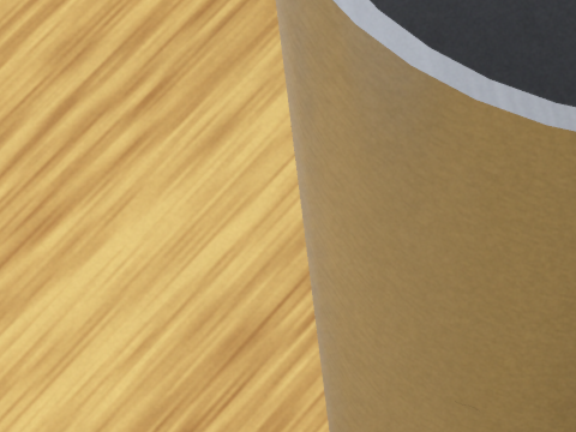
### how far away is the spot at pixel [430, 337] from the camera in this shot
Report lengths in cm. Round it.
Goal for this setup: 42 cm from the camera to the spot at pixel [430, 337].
37 cm.

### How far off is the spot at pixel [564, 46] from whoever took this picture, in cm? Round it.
It's roughly 42 cm from the lens.

